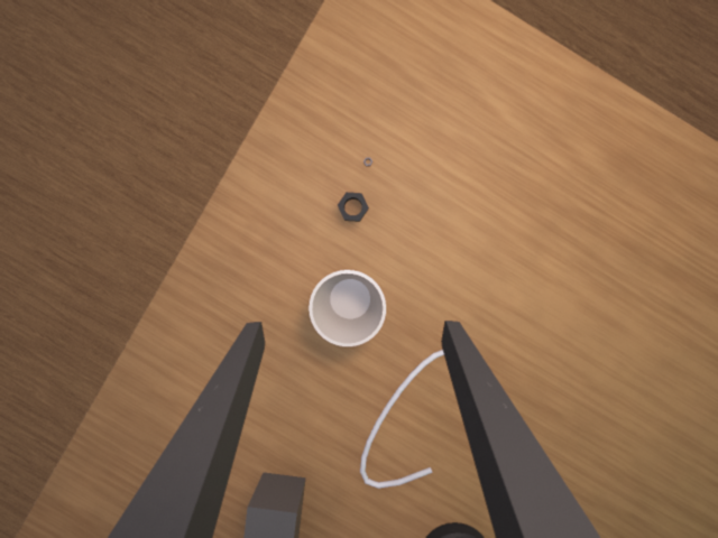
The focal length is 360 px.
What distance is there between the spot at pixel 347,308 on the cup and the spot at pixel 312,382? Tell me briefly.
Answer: Roughly 0.103 m in a straight line.
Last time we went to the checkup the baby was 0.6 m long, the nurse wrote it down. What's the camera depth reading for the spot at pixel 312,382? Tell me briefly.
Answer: That's 0.442 m.
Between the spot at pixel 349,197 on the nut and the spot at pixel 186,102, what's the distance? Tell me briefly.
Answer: Just about 1.031 m.
